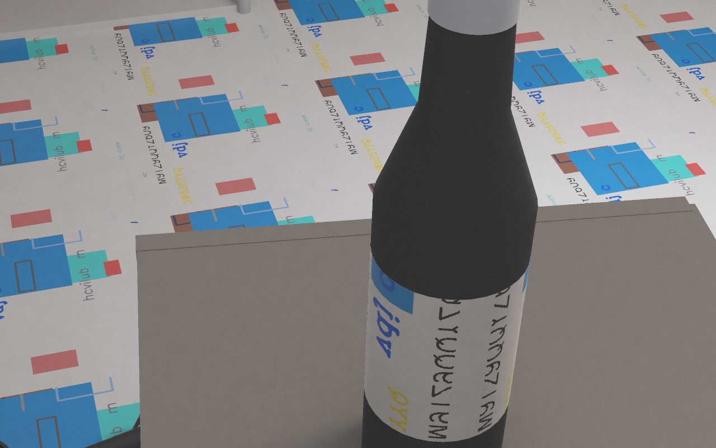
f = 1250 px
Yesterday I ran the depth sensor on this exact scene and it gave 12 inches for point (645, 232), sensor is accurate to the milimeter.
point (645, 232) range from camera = 12 inches
